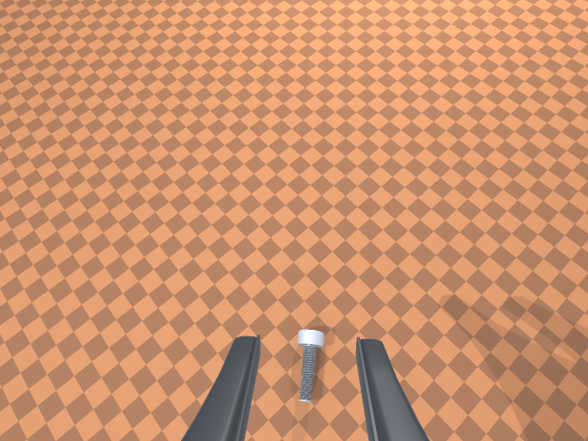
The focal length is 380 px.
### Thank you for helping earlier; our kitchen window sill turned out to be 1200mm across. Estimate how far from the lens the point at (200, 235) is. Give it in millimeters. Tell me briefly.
Roughly 266 mm from the viewpoint.

